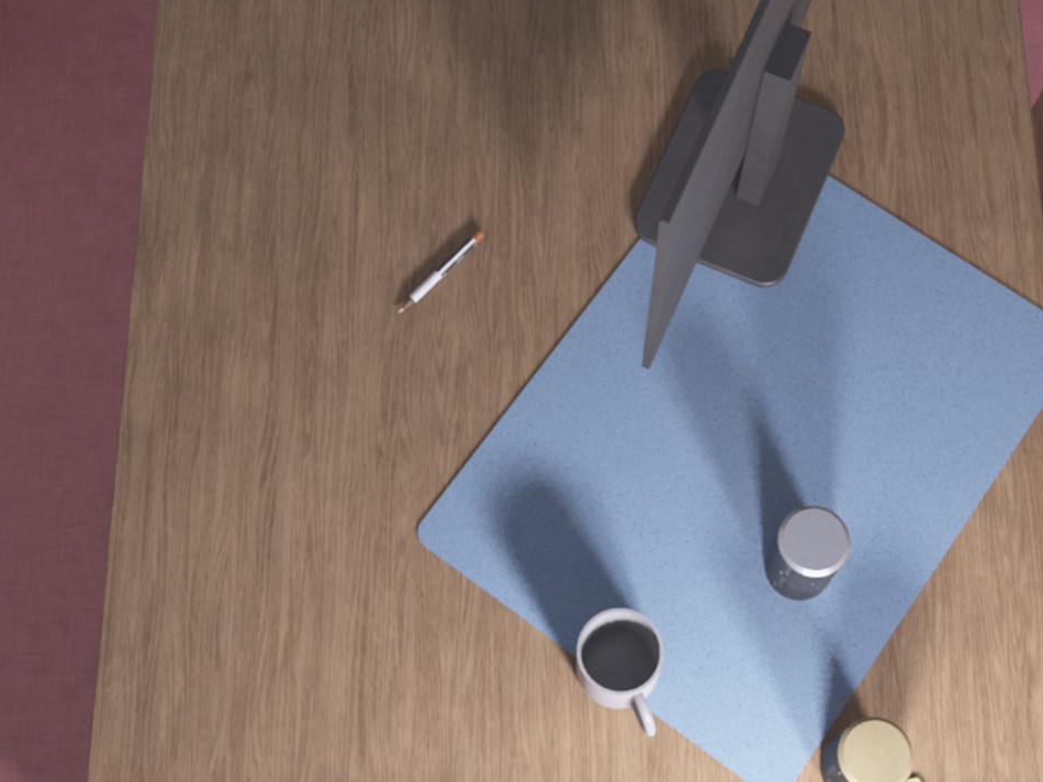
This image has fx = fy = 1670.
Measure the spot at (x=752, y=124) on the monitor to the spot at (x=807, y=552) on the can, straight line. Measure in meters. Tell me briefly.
0.41 m or so.
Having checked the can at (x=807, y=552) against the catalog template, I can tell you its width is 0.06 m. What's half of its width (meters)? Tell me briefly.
That comes to 0.03 m.
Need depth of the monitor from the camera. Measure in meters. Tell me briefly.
Depth: 1.51 m.
